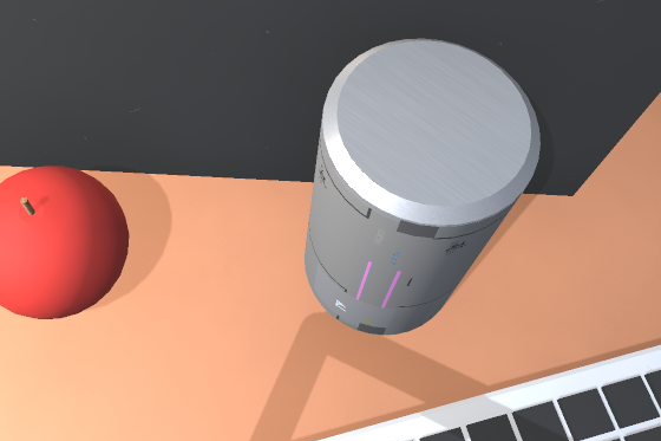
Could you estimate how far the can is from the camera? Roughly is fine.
Roughly 21 centimeters
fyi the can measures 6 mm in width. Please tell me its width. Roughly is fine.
That 6 mm doesn't fit this picture. I'd estimate 6 centimeters.
